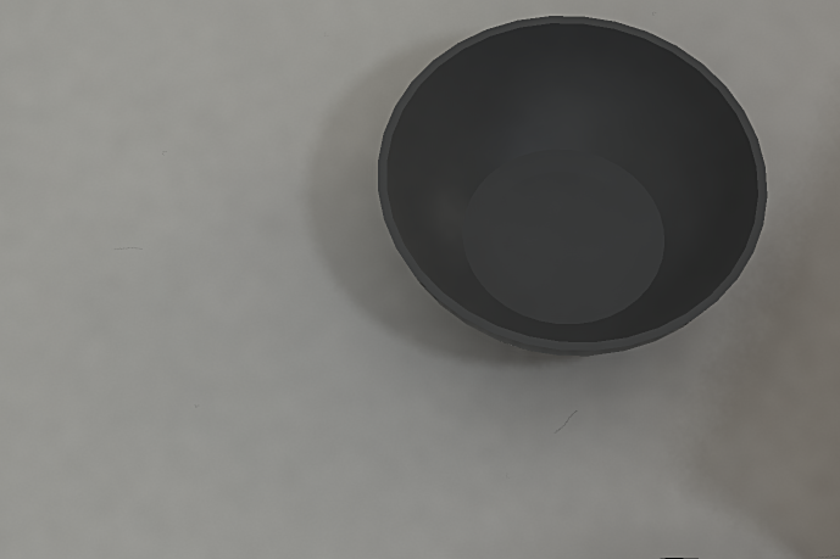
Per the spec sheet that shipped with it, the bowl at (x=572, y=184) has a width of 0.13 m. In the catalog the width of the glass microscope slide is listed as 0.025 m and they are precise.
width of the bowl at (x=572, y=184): 0.13 m
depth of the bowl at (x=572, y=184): 1.26 m
